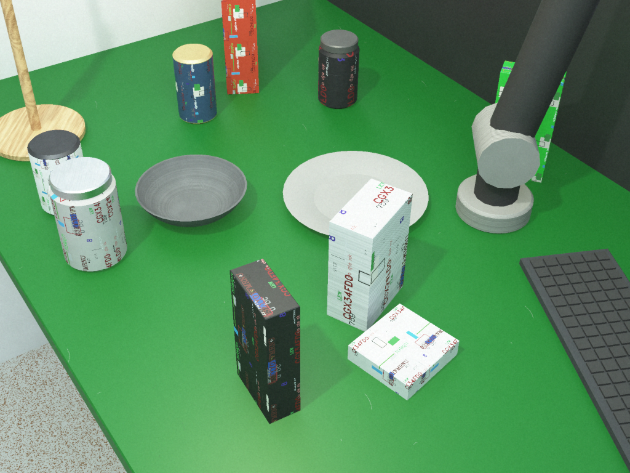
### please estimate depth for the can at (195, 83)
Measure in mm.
1403 millimeters

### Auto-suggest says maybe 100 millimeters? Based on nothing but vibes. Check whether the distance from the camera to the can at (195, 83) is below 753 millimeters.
no

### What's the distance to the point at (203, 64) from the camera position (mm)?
1388 millimeters

